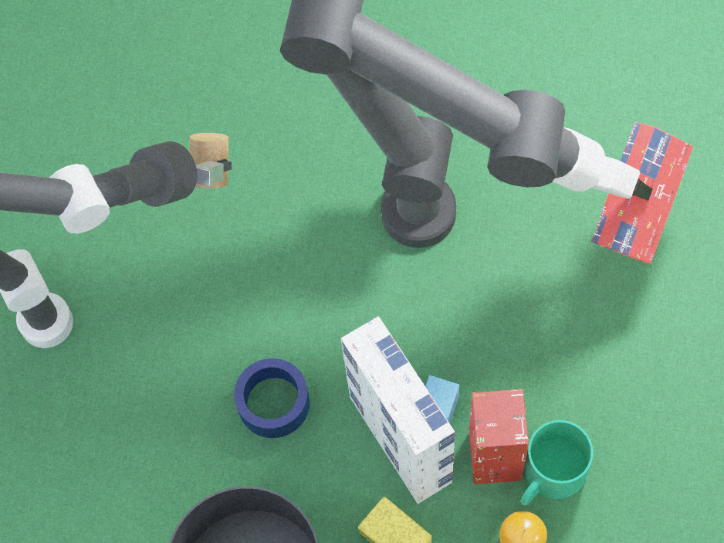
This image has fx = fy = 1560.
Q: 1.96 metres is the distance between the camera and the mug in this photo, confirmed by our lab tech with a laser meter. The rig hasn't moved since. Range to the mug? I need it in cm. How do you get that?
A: Distance from the camera ≈ 196.0 cm (as stated)
Answer: 196.0 cm
